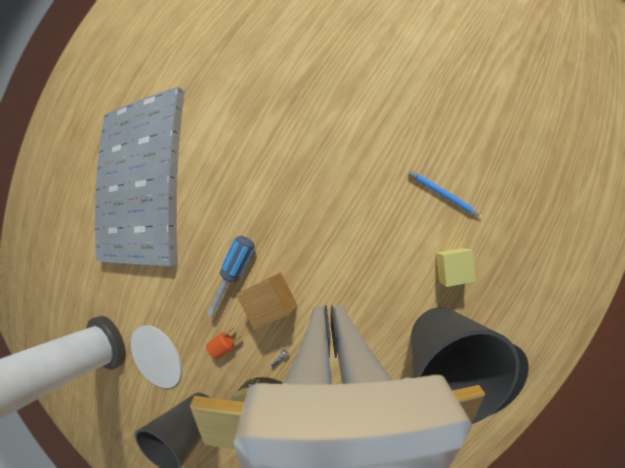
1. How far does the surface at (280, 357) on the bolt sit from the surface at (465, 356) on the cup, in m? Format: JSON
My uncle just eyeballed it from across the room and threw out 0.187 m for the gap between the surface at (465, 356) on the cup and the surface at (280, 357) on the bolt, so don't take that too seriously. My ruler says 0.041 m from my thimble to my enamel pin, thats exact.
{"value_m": 0.195}
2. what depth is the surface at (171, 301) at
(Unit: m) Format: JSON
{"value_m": 0.326}
